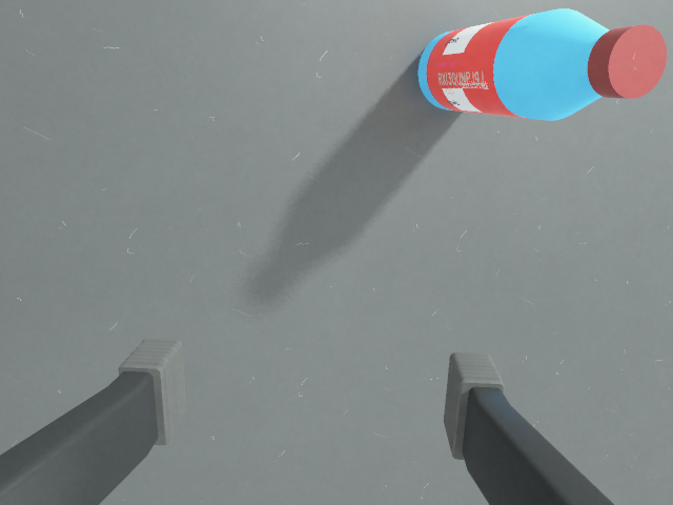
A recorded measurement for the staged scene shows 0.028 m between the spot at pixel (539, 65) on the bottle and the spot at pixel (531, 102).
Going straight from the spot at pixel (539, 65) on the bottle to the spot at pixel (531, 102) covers 0.028 m.
